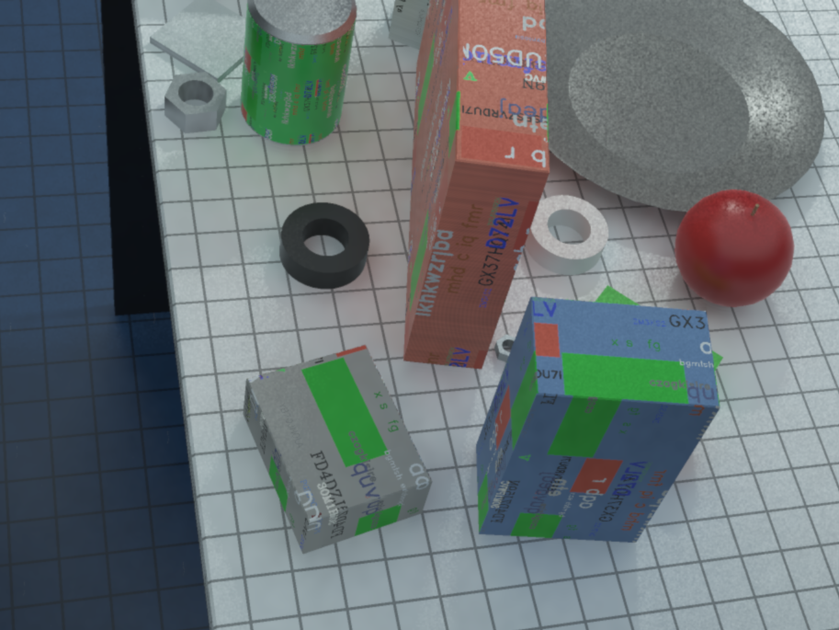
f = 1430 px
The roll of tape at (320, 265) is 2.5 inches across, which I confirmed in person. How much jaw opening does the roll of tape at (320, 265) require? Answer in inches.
2.5 inches
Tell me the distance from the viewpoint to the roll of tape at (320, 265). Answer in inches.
40.3 inches
